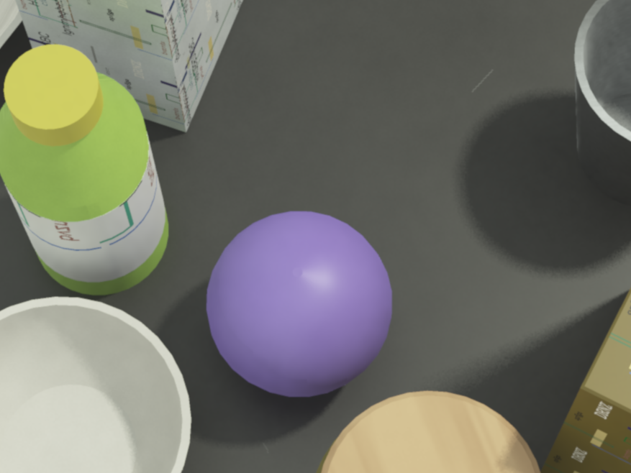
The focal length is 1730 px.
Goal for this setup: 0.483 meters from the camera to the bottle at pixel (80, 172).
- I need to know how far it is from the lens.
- 0.568 meters.
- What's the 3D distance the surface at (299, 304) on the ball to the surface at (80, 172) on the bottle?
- 0.087 meters.
